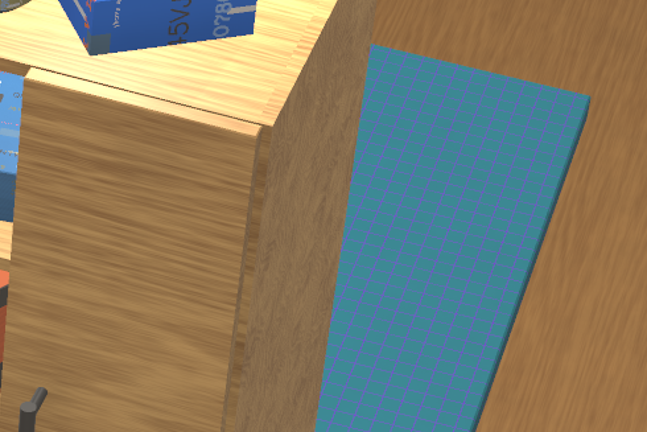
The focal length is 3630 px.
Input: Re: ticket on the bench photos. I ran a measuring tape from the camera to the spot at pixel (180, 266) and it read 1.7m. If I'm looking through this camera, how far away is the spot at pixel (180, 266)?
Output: 1.7m.
